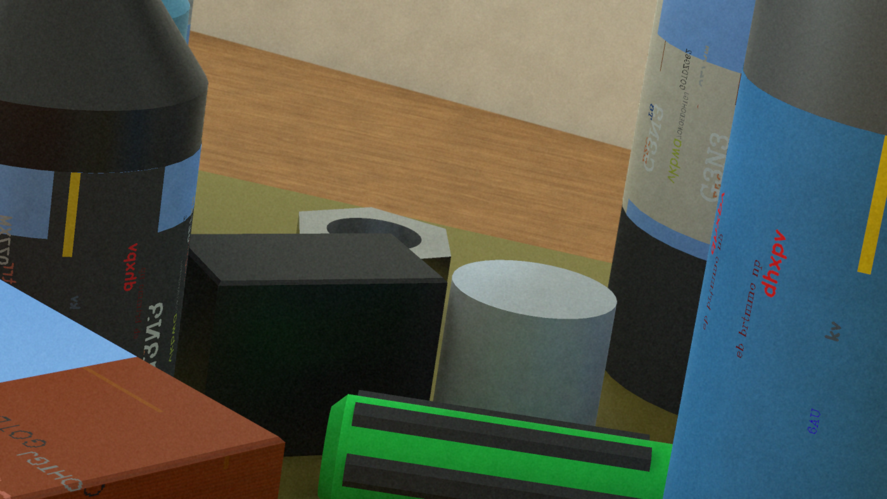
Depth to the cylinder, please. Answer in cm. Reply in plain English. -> 56 cm, roughly.
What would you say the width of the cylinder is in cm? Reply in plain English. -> It measures about 3.6 cm.
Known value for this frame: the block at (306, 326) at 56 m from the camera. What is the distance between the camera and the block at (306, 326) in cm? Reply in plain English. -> It looks closer to 56.2 cm, so I'd double-check that 56 m.
